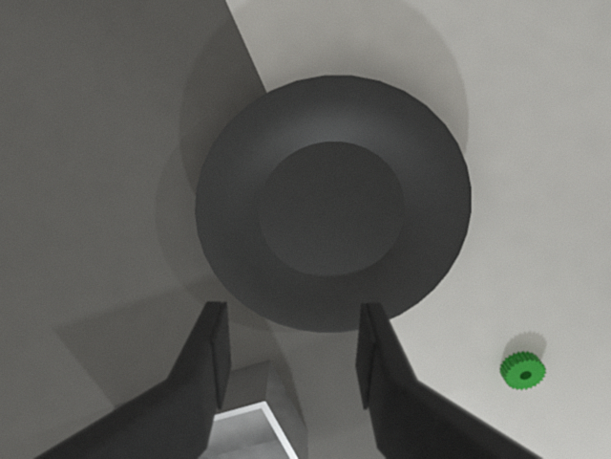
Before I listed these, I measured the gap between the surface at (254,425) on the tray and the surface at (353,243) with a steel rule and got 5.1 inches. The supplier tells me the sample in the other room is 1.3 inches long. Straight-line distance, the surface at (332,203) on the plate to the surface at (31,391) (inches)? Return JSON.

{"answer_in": 7.9}

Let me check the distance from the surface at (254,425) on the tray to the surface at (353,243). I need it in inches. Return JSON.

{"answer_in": 5.1}

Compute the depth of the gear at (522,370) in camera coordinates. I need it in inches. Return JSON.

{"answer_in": 7.9}

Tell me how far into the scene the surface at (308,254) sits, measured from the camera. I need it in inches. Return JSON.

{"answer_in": 6.9}

